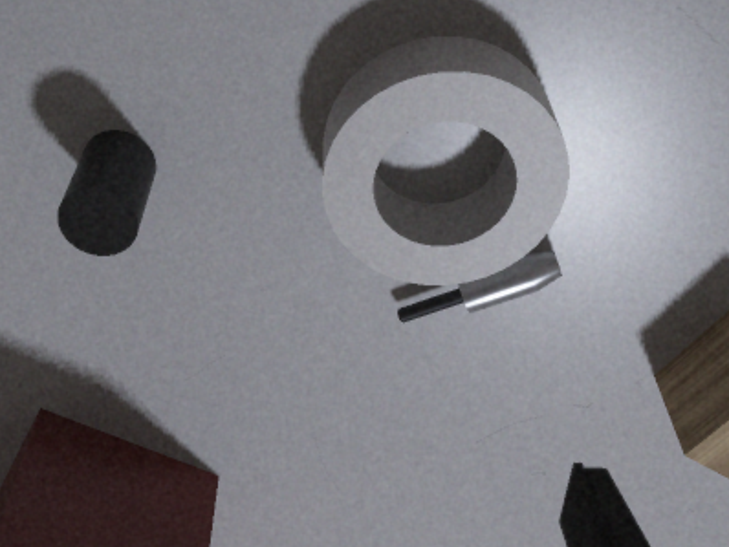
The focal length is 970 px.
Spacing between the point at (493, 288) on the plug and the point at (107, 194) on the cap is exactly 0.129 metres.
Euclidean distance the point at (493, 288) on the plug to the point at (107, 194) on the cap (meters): 0.129
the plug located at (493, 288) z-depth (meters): 0.324
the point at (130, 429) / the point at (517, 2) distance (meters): 0.215
